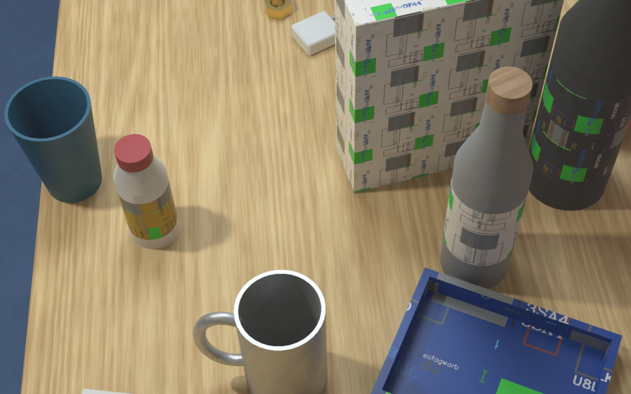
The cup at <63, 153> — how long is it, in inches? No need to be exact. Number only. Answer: 5
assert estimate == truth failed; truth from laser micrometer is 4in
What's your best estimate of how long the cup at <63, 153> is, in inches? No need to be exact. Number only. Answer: 4
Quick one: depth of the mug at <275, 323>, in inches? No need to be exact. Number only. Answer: 27
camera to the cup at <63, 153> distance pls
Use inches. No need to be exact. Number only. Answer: 29
